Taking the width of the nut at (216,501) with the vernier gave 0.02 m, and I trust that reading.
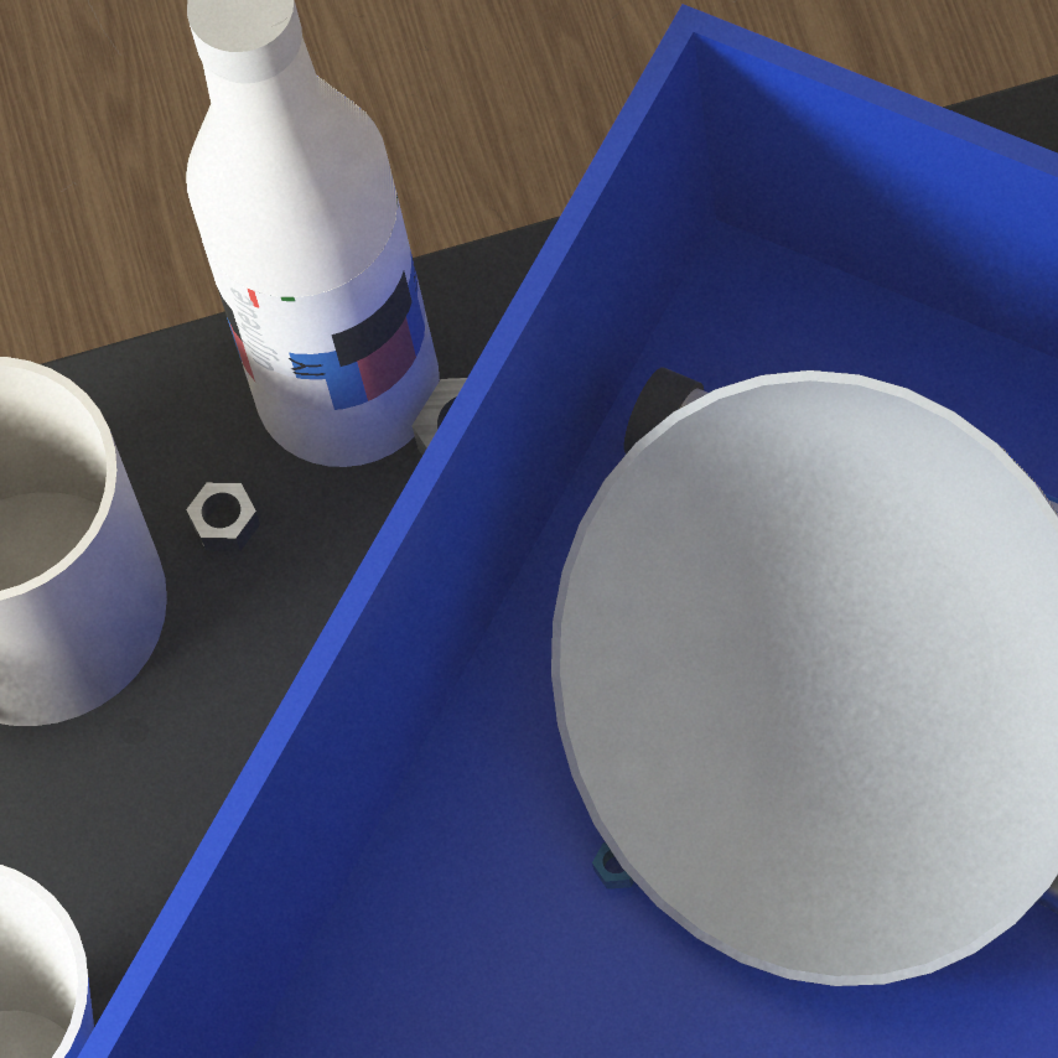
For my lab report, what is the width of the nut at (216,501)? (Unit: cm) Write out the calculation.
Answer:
True size ≈ 2.0 cm (as stated)
No estimate is needed, so the answer is 2.0 cm.
